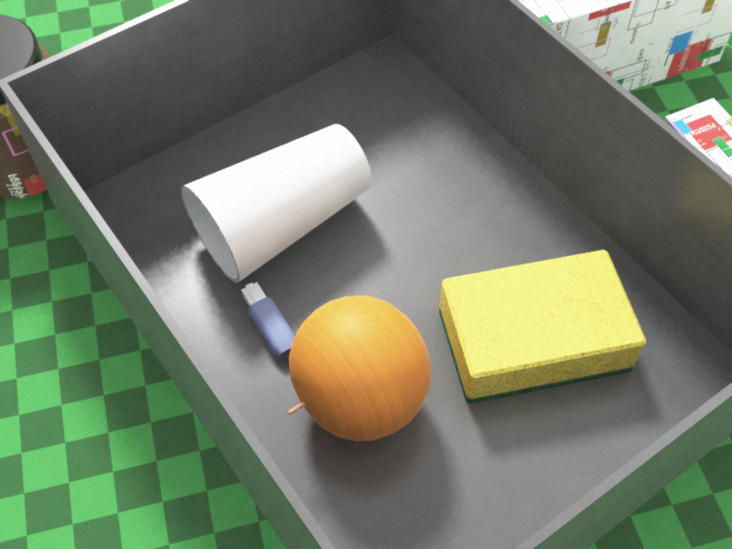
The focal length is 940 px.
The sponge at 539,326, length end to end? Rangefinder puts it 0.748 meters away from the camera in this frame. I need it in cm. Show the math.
Distance ~ 74.8 cm (given)
Opposite edges: (448, 343), (630, 306)
Span in pixels = sqrt((630 - 448)**2 + (343 - 306)**2) = 186 px
Real span = distance * span in pixels / focal length = 74.8 * 186 / 940 = 14.8 cm
